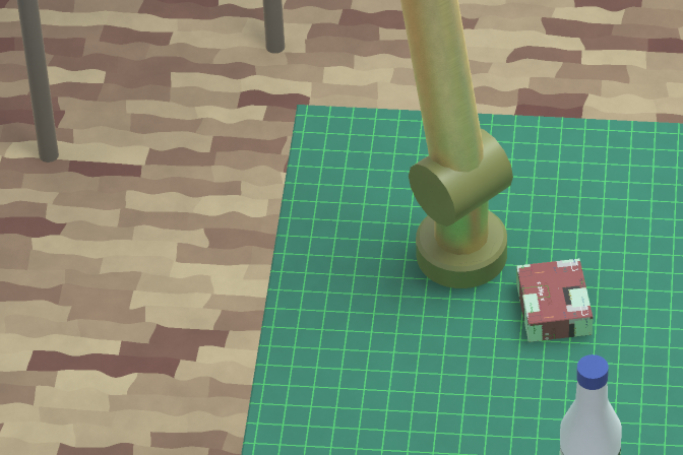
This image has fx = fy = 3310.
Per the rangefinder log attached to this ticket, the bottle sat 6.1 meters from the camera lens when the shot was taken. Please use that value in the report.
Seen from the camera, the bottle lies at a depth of 6.1 meters.
